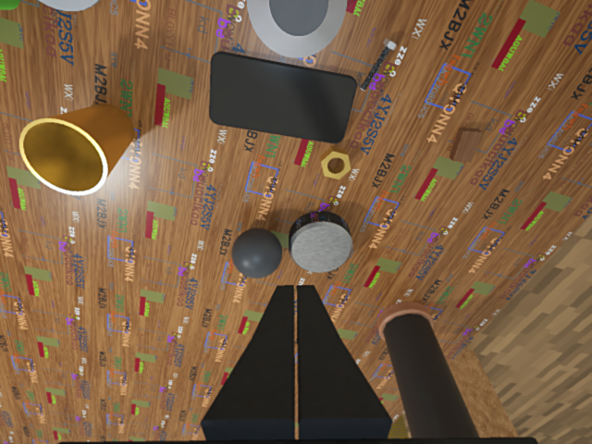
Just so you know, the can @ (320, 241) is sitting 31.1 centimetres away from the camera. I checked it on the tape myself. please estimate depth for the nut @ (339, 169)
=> approximately 29.2 centimetres
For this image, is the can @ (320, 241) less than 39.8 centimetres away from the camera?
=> yes
